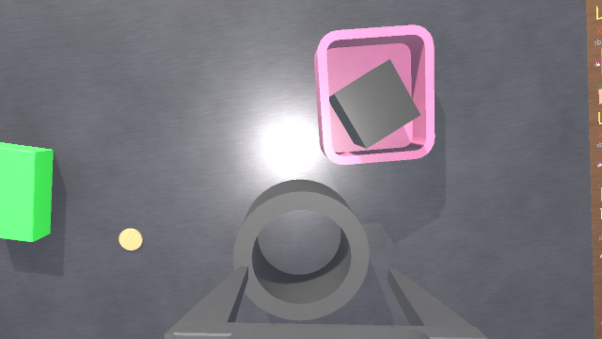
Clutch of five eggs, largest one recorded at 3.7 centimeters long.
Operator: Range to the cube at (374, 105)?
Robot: 23 centimeters
